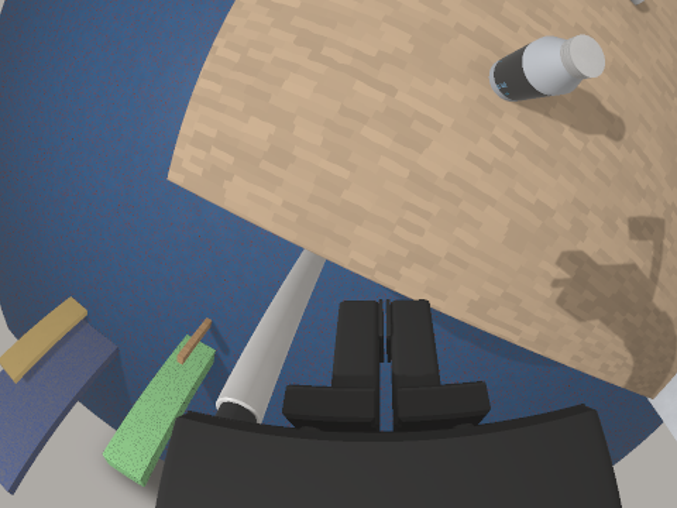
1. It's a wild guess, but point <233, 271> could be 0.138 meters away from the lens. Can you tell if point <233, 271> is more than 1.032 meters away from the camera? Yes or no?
yes
